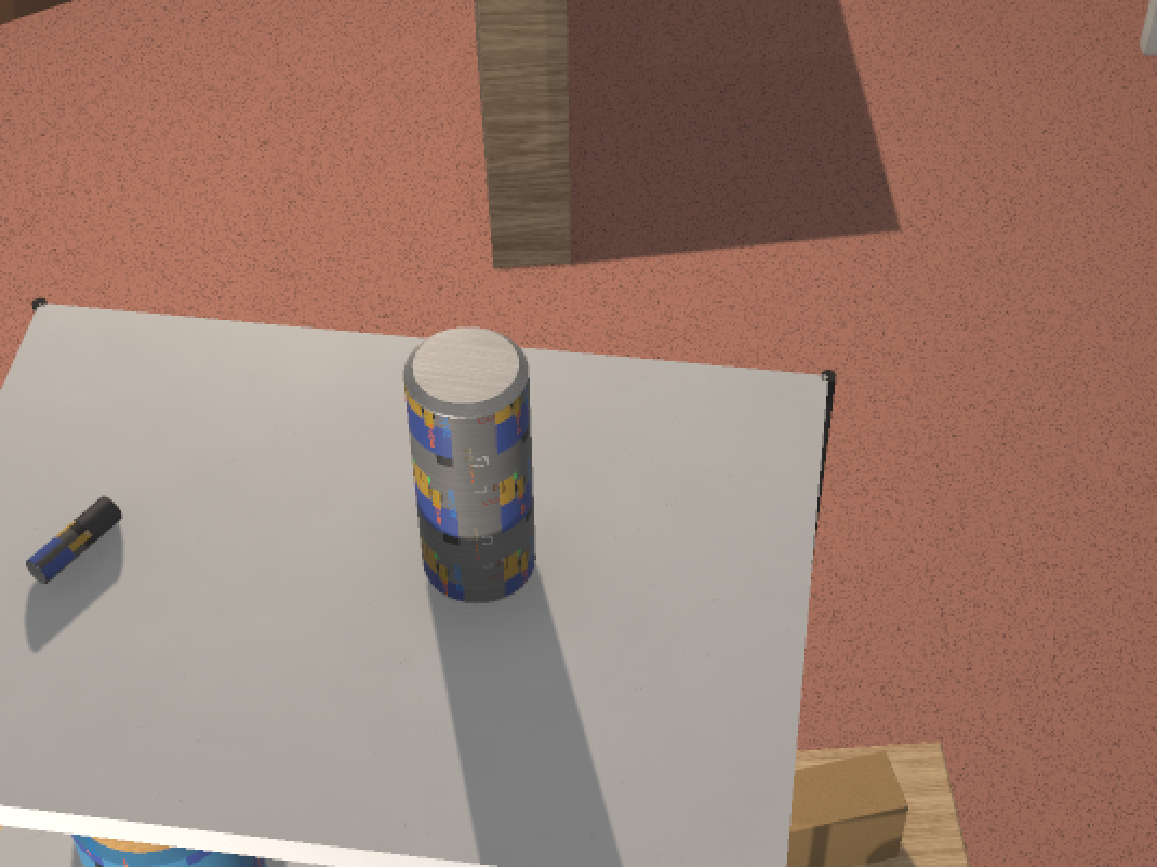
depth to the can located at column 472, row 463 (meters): 0.873
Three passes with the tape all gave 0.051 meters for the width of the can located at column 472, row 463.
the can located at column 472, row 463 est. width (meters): 0.051
